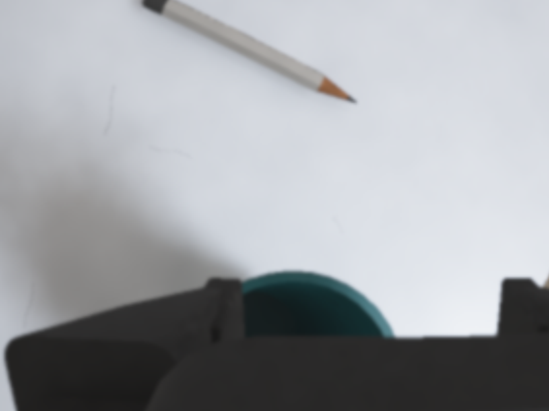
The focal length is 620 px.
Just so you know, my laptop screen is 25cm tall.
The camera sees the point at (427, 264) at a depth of 29cm.
